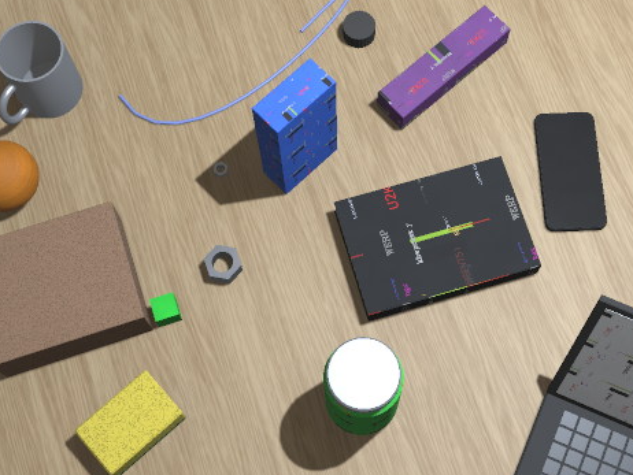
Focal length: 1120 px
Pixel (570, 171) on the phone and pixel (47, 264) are 2 ft apart.
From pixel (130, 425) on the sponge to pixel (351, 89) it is 1.6 ft.
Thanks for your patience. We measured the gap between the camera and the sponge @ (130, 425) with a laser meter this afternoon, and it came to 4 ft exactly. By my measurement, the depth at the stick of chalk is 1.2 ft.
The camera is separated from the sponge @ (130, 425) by 4 ft.
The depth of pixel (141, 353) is 4.2 ft.
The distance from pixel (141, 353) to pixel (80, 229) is 0.5 ft.
